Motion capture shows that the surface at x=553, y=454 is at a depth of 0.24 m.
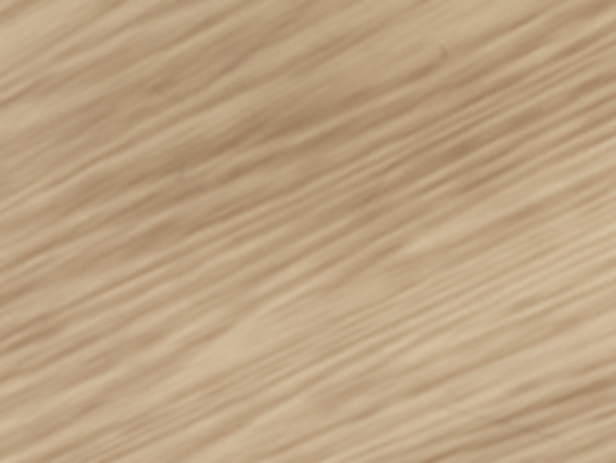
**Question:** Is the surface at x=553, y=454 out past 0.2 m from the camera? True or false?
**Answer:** true

